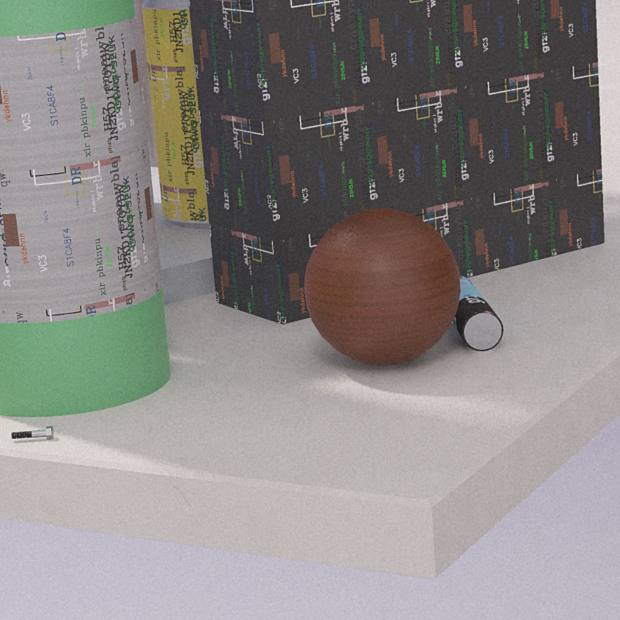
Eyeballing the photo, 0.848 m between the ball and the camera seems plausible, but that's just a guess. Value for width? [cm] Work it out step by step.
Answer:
Distance from the camera ≈ 79.9 cm
Edge pixels: (308, 311), (455, 262)
Span in pixels = √((455 - 308)² + (311 - 262)²) = 155 px
Focal length ≈ 1900 px
Actual span = distance from the camera · span in pixels / focal length = 79.9 · 155 / 1900 = 6.5 cm
